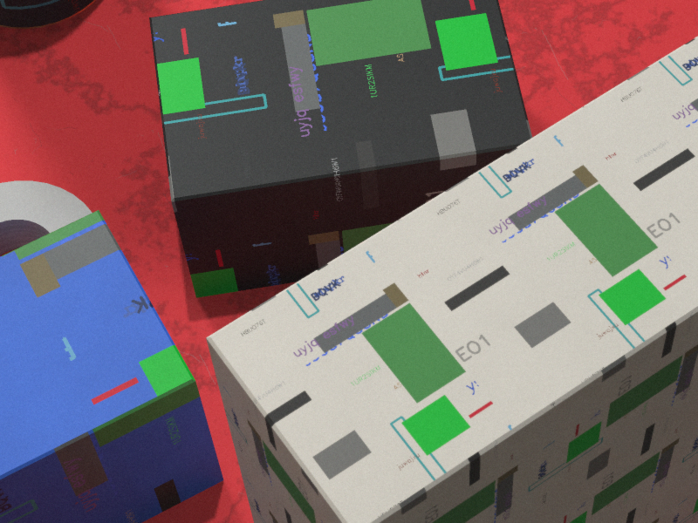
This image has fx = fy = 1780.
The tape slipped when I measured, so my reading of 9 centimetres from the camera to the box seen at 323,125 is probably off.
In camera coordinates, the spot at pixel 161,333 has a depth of 54 centimetres.
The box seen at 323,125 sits 59 centimetres from the camera.
